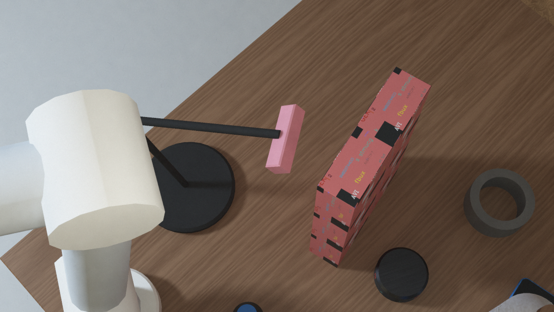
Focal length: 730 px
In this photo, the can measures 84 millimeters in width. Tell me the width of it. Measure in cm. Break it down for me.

Physical size = 8.4 cm (as stated)
So the width is 8.4 cm.
